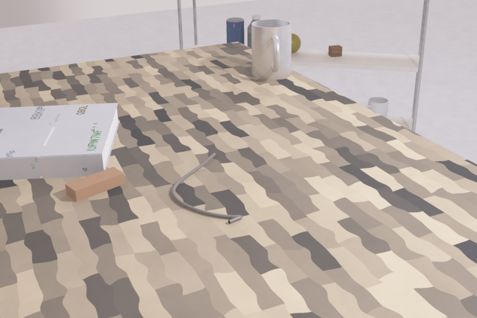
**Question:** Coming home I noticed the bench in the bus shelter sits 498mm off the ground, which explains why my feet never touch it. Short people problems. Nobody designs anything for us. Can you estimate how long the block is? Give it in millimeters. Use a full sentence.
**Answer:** The longest visible dimension of the block is 65mm.

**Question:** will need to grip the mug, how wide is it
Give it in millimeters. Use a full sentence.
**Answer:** Edge to edge, the mug spans 63mm.

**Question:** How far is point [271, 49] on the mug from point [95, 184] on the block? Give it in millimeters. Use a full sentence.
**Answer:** The Euclidean distance from point [271, 49] on the mug to point [95, 184] on the block measures 443mm.

